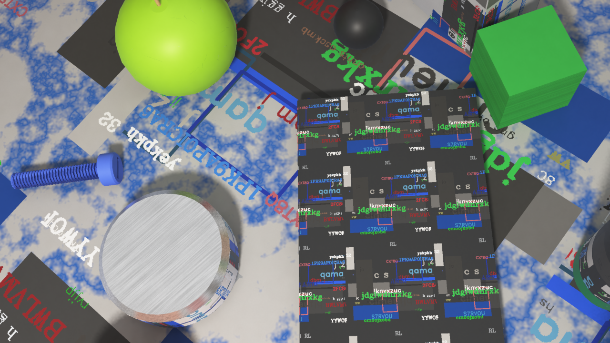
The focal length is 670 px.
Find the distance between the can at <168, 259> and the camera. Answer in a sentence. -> The camera is 414 mm from the can at <168, 259>.
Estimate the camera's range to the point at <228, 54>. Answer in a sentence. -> It's about 456 mm away.
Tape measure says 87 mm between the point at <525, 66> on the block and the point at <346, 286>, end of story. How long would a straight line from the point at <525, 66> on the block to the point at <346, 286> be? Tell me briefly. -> 87 mm
